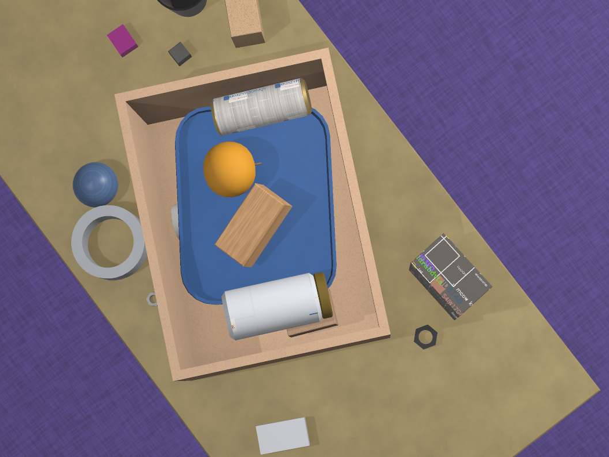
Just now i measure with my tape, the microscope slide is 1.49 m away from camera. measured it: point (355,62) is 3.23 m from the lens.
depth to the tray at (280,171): 2.39 m.
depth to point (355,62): 3.23 m.
